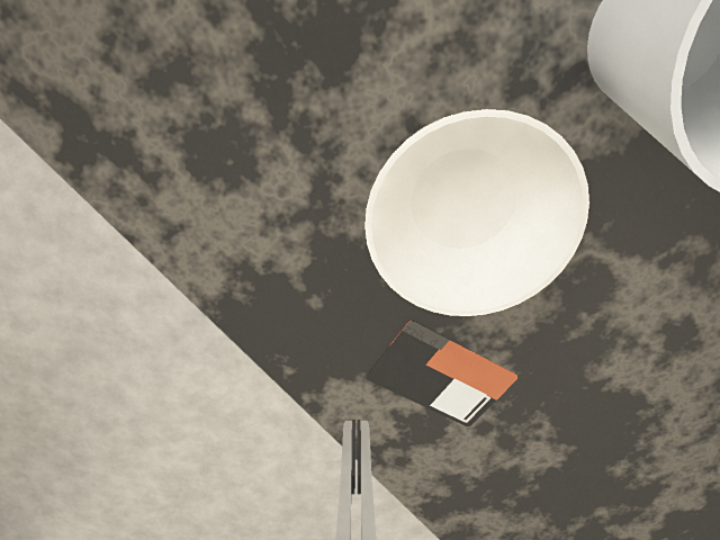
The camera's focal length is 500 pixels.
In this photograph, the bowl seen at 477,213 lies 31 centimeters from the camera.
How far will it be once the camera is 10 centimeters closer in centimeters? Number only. 21
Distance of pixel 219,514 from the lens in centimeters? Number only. 181.6
